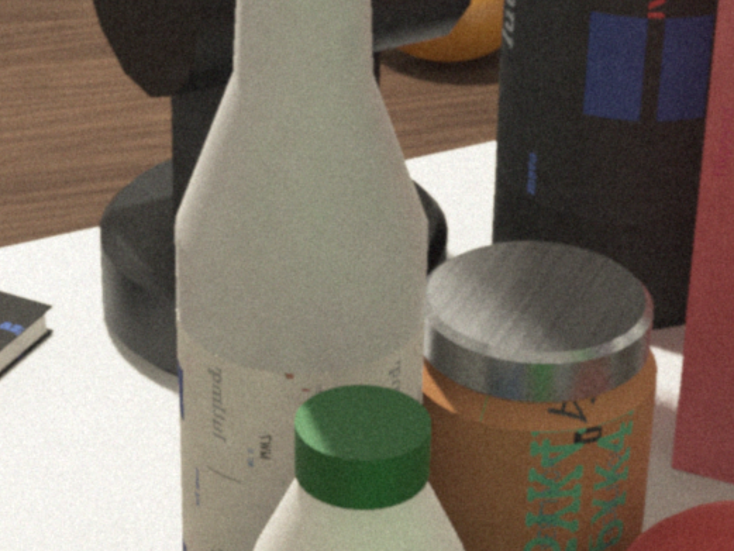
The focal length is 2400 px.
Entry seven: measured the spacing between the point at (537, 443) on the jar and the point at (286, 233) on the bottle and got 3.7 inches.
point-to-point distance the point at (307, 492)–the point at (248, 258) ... 2.2 inches
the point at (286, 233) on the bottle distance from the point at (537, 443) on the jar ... 3.7 inches
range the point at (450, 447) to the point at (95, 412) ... 7.1 inches
